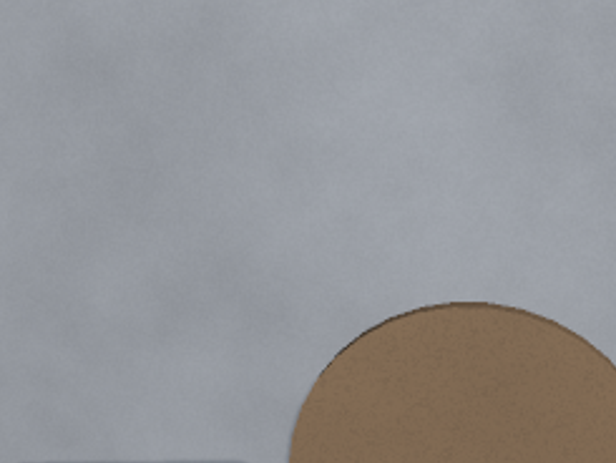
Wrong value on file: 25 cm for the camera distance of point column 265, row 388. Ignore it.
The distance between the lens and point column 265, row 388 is 21 cm.
